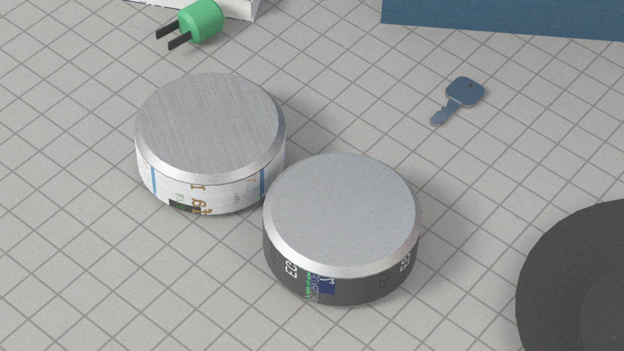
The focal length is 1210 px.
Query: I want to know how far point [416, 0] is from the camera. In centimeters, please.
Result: 76.5 cm
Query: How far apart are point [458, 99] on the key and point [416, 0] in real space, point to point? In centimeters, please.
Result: 7.4 cm
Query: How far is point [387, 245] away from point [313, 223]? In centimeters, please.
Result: 4.1 cm
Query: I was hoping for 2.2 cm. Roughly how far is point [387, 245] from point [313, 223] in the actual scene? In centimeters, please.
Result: 4.1 cm
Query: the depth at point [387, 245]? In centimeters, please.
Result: 62.5 cm
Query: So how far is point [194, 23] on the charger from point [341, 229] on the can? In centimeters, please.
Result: 19.1 cm
